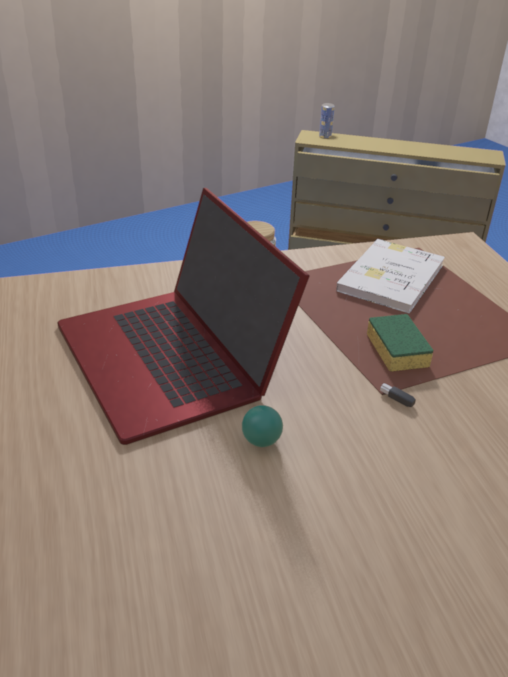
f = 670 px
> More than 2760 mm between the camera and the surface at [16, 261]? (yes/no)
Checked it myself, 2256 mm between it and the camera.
no
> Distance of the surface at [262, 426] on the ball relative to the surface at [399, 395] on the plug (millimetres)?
approximately 169 mm
